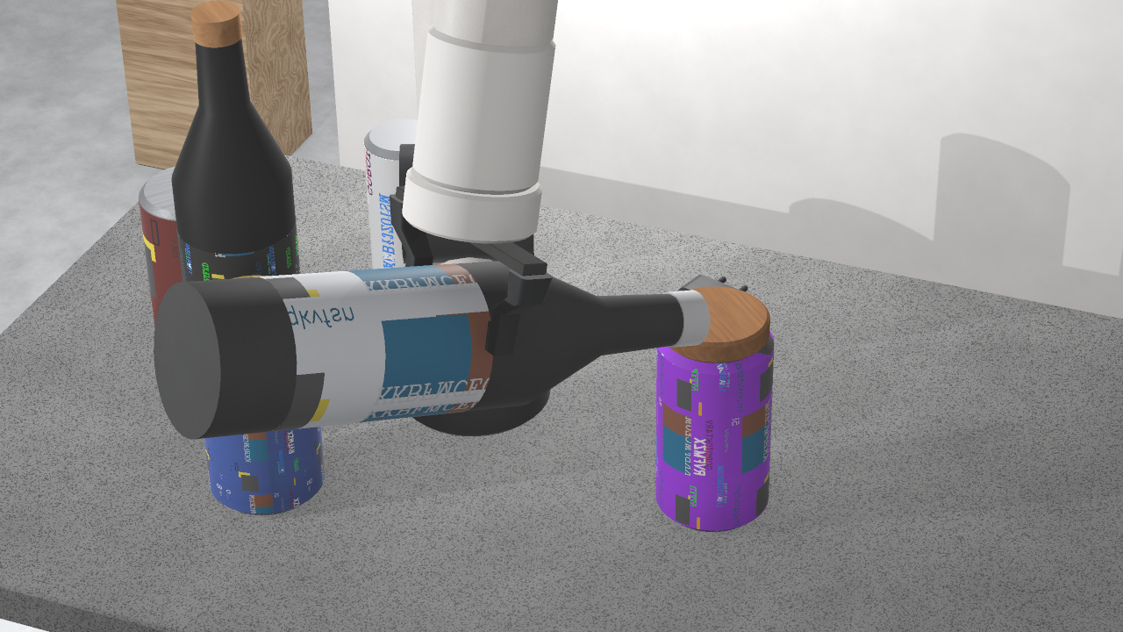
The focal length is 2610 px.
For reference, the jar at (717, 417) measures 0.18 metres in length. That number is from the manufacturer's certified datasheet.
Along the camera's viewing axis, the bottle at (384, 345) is 1.48 metres out.
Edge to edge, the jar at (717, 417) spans 0.08 metres.
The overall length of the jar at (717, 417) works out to 0.18 metres.
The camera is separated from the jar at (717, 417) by 1.84 metres.
